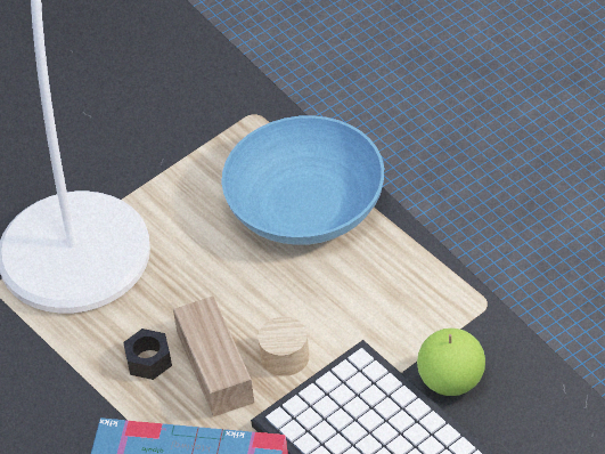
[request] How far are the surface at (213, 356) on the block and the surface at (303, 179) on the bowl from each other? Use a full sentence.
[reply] As the crow flies, the surface at (213, 356) on the block to the surface at (303, 179) on the bowl is 0.25 metres.
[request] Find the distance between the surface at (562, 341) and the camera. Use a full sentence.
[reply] The z-distance from the camera to the surface at (562, 341) is 3.05 metres.
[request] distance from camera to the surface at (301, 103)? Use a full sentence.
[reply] In camera coordinates, the surface at (301, 103) has a depth of 3.34 metres.
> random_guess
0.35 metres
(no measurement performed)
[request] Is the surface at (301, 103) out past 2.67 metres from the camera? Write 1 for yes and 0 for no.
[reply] 1
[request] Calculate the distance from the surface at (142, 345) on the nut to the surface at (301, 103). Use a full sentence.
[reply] A string stretched from the surface at (142, 345) on the nut to the surface at (301, 103) would measure 1.15 metres.
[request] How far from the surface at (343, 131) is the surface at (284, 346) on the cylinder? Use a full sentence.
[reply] The vector from the surface at (284, 346) on the cylinder to the surface at (343, 131) has a length of 0.26 metres.
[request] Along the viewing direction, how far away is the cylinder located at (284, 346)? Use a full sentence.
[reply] The range from the camera to the cylinder located at (284, 346) is 2.19 metres.
